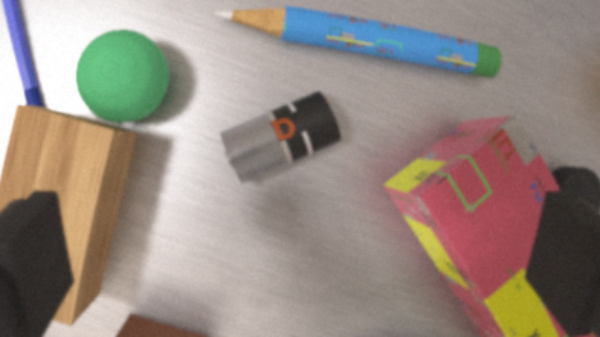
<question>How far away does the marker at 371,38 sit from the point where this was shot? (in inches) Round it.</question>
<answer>9</answer>
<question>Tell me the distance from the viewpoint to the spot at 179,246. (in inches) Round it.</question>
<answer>9</answer>
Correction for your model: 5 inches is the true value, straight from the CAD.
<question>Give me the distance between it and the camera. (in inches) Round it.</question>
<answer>5</answer>
